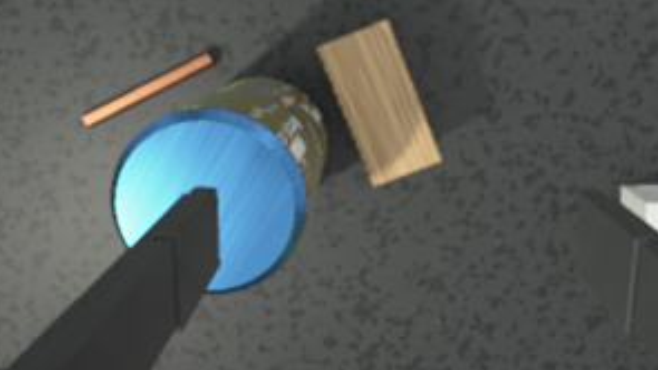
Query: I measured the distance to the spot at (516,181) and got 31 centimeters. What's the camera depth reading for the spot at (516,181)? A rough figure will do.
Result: 31 centimeters, as you mentioned.
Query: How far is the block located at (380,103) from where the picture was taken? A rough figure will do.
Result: The depth is 26 centimeters.
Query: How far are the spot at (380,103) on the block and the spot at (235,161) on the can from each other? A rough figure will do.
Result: I get 9 centimeters.
